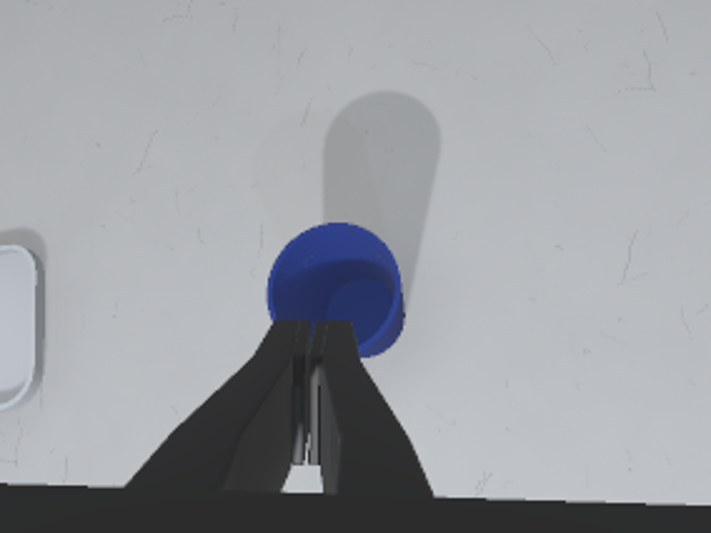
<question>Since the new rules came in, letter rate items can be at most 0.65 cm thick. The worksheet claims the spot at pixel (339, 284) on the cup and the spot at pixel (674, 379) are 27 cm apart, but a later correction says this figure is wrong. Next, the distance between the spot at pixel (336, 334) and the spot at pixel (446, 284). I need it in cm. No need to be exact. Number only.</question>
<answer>34</answer>
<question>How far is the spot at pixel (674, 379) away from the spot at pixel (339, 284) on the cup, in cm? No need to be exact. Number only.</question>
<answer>20</answer>
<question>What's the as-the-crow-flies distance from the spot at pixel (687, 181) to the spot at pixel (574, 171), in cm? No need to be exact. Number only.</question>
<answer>6</answer>
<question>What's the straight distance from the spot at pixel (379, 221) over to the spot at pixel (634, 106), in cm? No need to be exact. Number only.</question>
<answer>17</answer>
